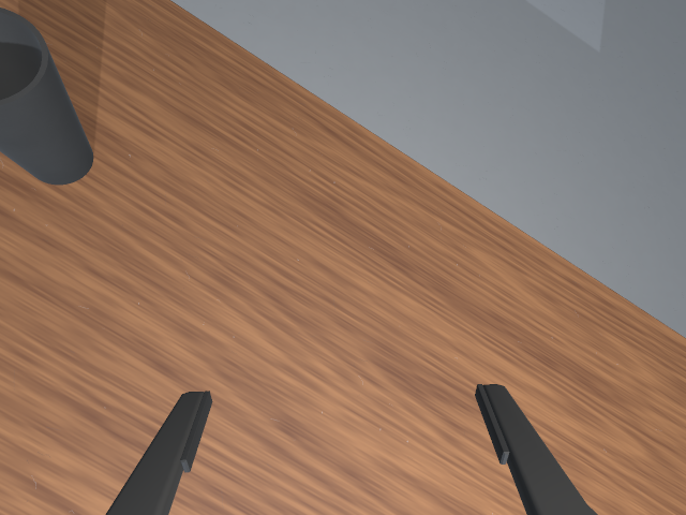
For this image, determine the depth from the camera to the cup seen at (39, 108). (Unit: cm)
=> 23.2 cm.
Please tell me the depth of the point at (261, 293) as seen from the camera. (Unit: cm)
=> 32.9 cm.
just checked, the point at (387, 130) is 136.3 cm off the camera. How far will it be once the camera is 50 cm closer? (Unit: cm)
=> 86.3 cm.
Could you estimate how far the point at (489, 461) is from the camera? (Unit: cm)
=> 33.8 cm.
